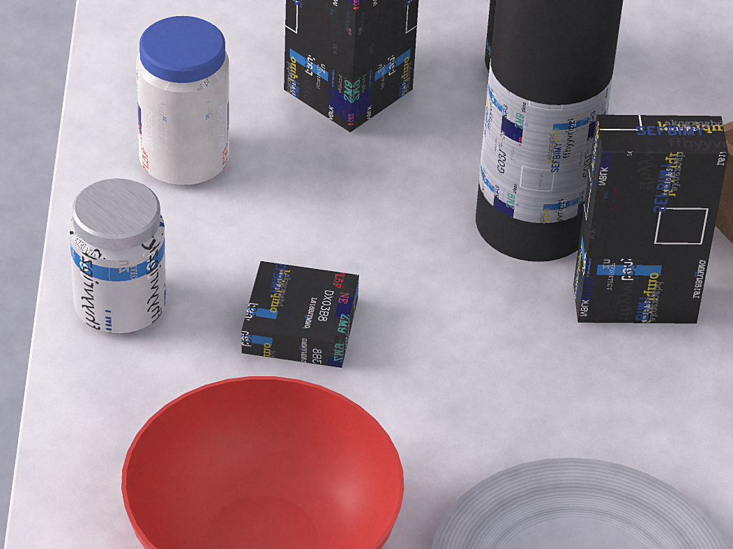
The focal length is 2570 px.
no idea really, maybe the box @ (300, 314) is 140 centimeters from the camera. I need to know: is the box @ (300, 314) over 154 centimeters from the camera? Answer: Yes
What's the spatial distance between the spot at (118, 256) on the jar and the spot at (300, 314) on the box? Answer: Approx. 14 centimeters
